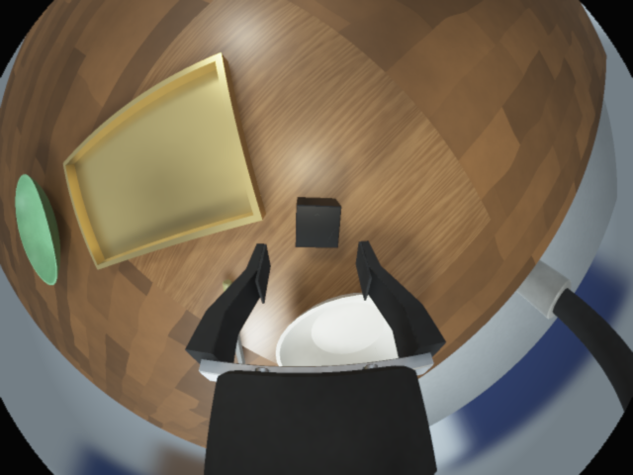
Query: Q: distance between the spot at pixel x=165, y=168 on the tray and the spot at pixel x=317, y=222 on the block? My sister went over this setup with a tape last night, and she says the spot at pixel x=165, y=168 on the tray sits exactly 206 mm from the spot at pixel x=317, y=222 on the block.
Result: 206 mm, as you mentioned.
